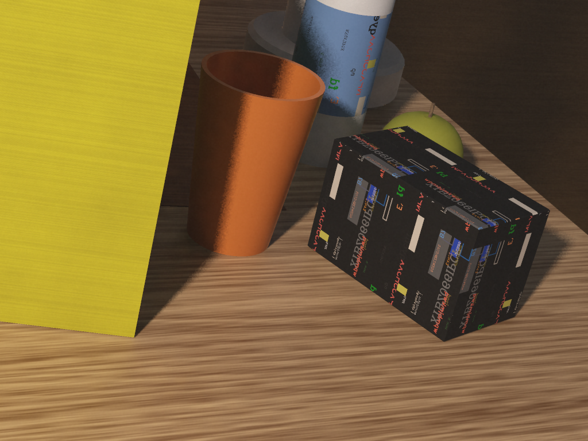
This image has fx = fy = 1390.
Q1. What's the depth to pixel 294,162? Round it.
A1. About 82 centimetres

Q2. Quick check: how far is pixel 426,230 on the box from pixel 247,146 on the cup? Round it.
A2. About 11 centimetres

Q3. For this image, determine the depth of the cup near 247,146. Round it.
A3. About 80 centimetres

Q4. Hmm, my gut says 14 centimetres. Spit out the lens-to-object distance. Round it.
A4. About 80 centimetres

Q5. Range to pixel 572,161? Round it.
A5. About 314 centimetres

